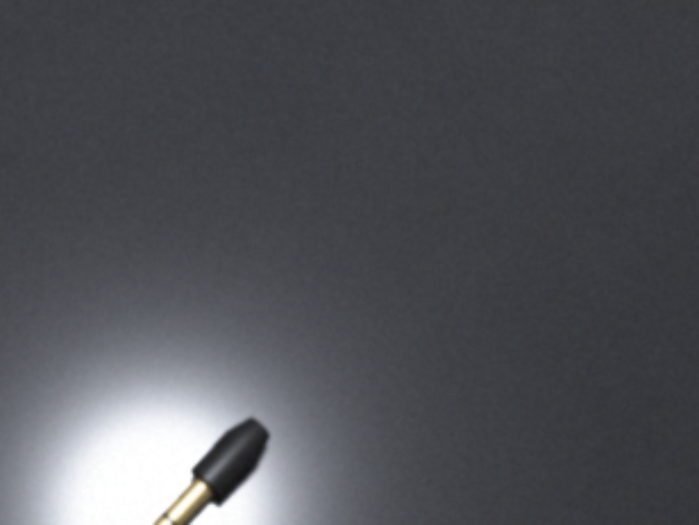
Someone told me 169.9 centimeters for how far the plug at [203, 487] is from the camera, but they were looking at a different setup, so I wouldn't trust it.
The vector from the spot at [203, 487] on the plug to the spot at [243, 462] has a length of 1.2 centimeters.
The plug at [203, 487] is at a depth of 22.2 centimeters.
